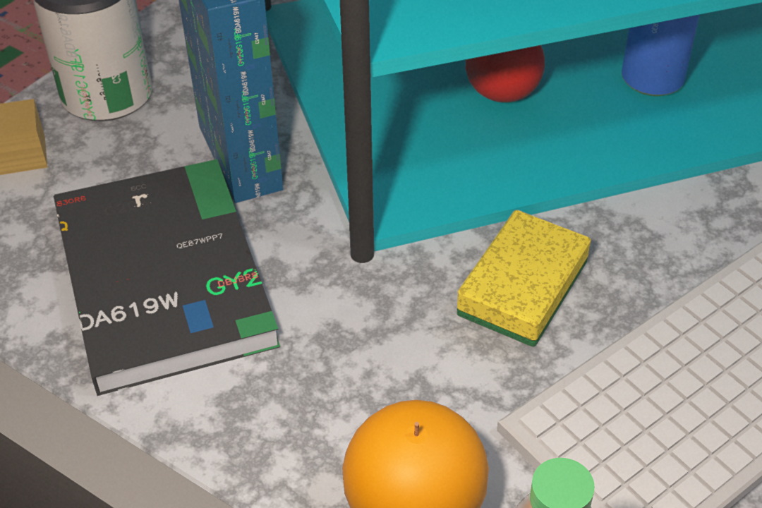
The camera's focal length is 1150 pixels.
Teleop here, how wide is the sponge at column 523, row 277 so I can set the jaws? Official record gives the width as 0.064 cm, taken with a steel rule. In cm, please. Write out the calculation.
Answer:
0.064 cm can't be right, so I'll go by the picture.
Distance from the camera ≈ 79.2 cm
Edge pixels: (485, 253), (563, 300)
Size in pixels = √((563 - 485)² + (300 - 253)²) = 91 px
Actual size = distance from the camera · size in pixels / focal length = 79.2 · 91 / 1150 = 6.3 cm
